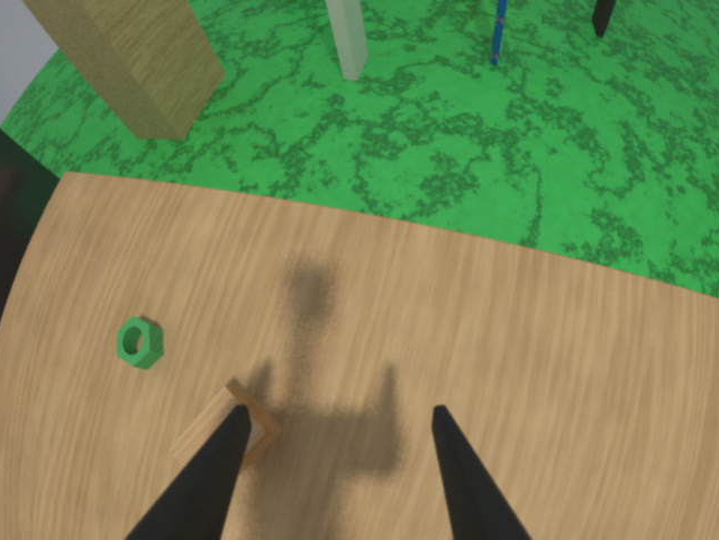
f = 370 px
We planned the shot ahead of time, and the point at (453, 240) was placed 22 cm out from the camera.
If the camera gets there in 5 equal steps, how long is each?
4.4 cm.
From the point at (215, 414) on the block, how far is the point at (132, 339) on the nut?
9.7 cm.
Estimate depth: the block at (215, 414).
17.5 cm.
